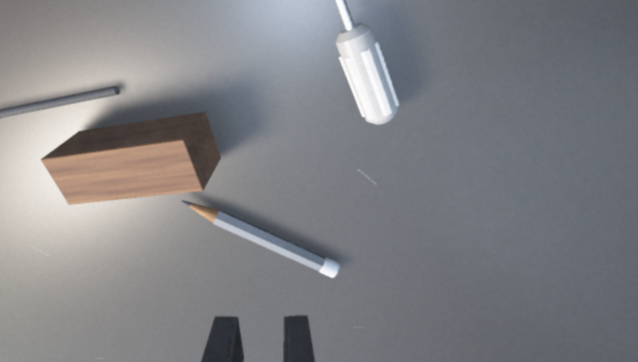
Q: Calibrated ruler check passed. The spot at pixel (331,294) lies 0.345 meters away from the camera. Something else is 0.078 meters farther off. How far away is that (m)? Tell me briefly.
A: That comes to 0.423 meters.
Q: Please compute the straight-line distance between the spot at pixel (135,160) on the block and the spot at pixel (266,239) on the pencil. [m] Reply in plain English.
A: Straight-line distance, the spot at pixel (135,160) on the block to the spot at pixel (266,239) on the pencil: 0.119 meters.
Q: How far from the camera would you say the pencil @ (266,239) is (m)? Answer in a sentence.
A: The distance between the lens and the pencil @ (266,239) is 0.298 meters.
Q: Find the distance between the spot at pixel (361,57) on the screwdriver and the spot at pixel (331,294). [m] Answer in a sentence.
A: The straight-line distance between the spot at pixel (361,57) on the screwdriver and the spot at pixel (331,294) is 0.22 meters.
